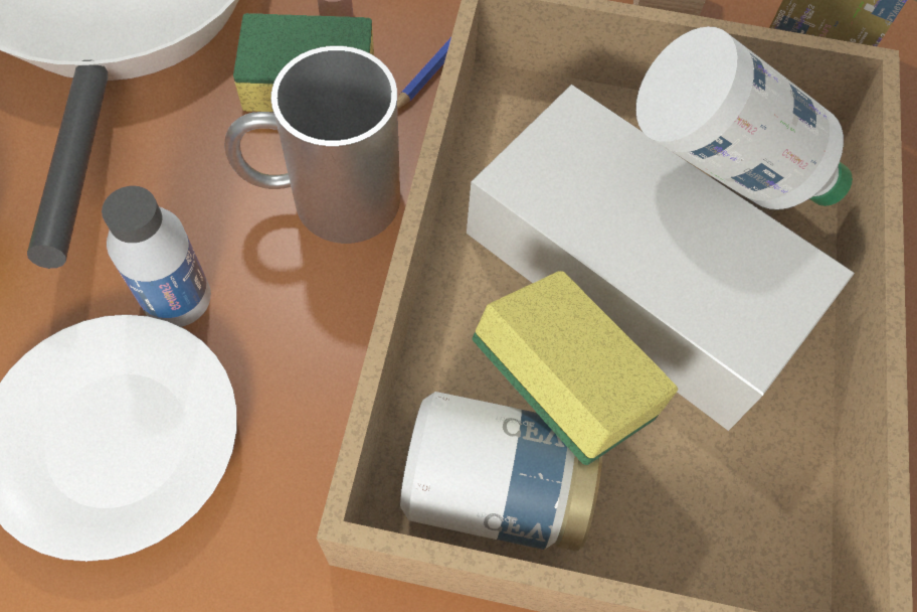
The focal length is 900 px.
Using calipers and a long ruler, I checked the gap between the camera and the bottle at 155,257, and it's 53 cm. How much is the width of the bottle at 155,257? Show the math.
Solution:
Depth ≈ 53.0 cm, as given
Endpoints: (119, 273), (188, 239)
Size in pixels = sqrt((188 - 119)^2 + (273 - 239)^2) = 77 px
True size = depth * size in pixels / focal length = 53.0 * 77 / 900 = 4.5 cm
